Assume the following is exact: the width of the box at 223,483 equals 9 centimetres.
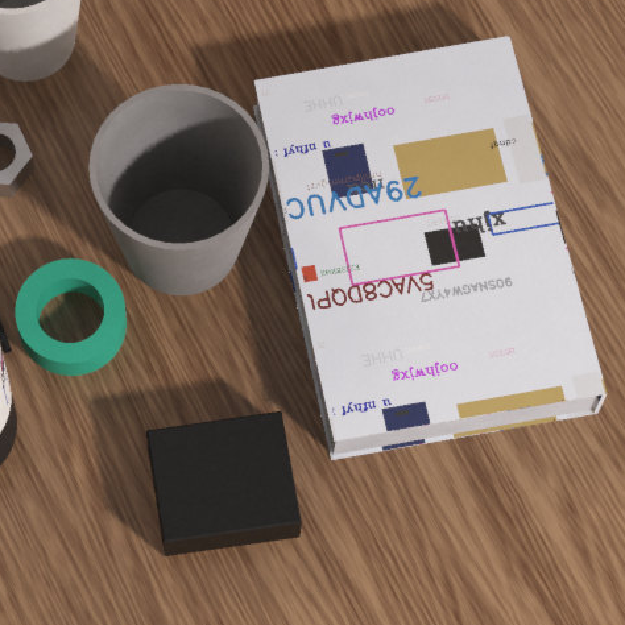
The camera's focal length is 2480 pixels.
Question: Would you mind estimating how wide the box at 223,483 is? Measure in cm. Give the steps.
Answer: Real size = 9.0 cm (given)
Answer: 9.0 cm
